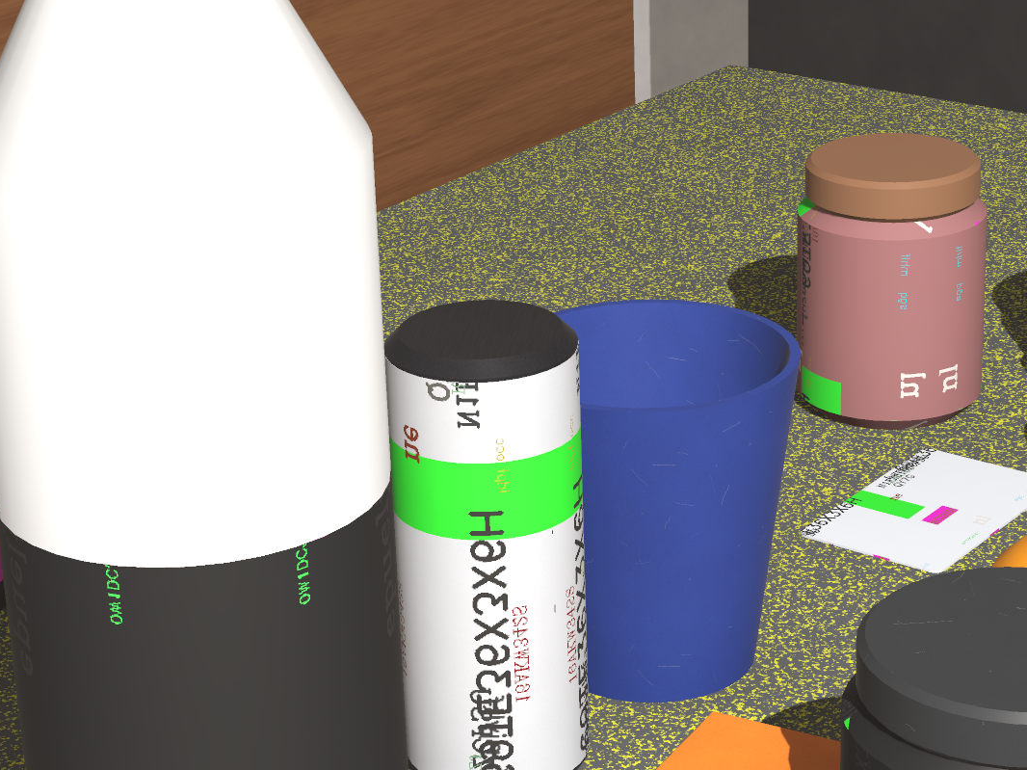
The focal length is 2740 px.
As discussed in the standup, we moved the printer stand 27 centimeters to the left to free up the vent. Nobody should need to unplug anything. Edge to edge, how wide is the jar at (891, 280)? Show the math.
Depth ~ 99.6 cm
Endpoints: (797, 278), (983, 284)
Size in the image = sqrt((983 - 797)**2 + (284 - 278)**2) = 186 px
Actual size = depth * size in the image / focal length = 99.6 * 186 / 2740 = 6.8 cm
